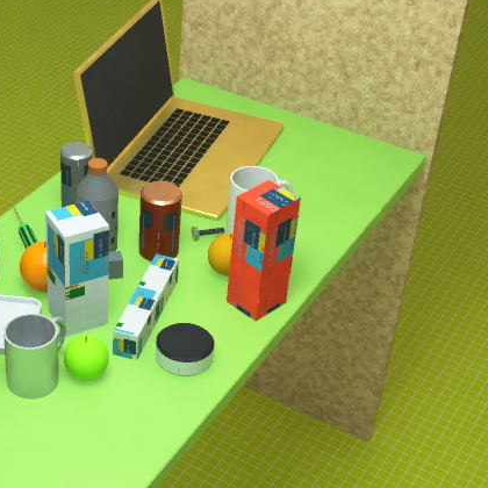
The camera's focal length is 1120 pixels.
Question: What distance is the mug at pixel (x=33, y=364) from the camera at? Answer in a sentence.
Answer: The depth of the mug at pixel (x=33, y=364) is 1.53 meters.

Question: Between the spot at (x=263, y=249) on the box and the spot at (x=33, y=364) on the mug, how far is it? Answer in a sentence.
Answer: Between the spot at (x=33, y=364) on the mug and the spot at (x=263, y=249) on the box, the distance is 0.38 meters.

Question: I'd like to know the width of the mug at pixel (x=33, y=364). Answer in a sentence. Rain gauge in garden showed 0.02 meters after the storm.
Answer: The span of the mug at pixel (x=33, y=364) from edge to edge is 0.07 meters.

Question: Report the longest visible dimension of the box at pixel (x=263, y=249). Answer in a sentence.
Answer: The overall length of the box at pixel (x=263, y=249) works out to 0.22 meters.

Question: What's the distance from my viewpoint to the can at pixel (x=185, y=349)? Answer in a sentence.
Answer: In camera coordinates, the can at pixel (x=185, y=349) has a depth of 1.6 meters.

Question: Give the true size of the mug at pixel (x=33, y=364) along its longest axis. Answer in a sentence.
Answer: The span of the mug at pixel (x=33, y=364) along its longest direction is 0.12 meters.

